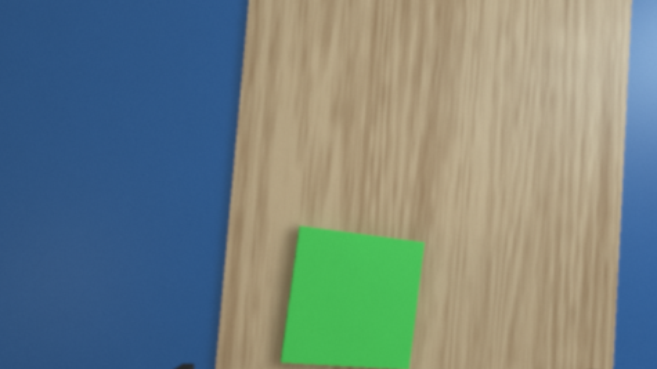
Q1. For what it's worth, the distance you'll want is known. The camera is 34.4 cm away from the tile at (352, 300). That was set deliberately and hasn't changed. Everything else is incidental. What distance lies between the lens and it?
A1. 34.4 cm

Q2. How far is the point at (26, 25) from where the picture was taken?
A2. 32.1 cm

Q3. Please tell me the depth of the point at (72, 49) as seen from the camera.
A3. 32.5 cm

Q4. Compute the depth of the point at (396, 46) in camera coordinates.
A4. 36.9 cm

